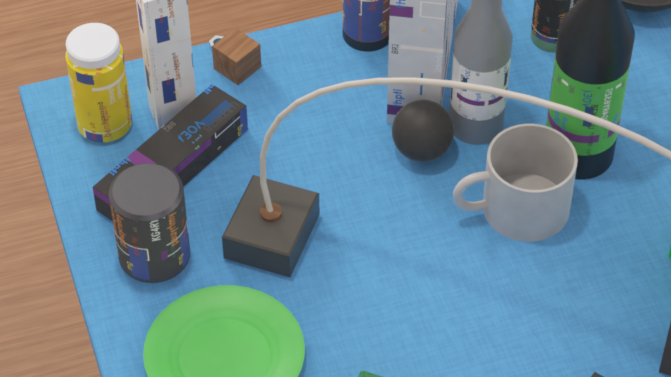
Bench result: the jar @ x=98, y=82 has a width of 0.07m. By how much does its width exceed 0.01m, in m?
0.06m
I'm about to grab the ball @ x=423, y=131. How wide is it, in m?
0.08m
